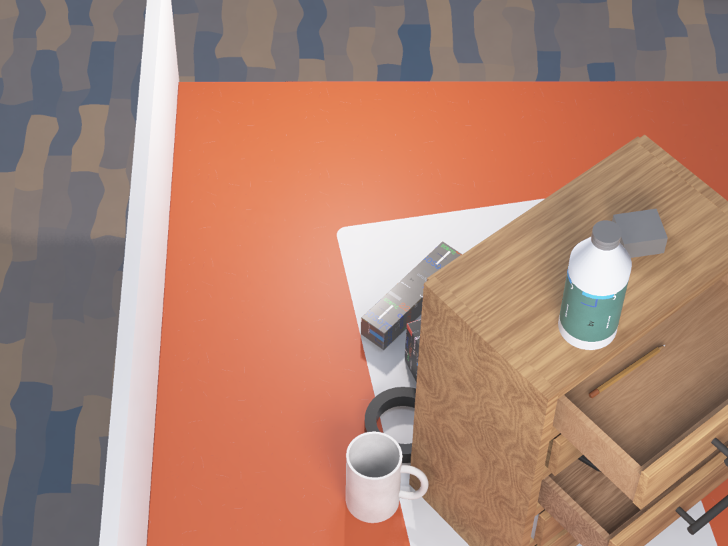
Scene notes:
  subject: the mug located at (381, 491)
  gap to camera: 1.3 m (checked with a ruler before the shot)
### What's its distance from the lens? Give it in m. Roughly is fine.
1.3 m

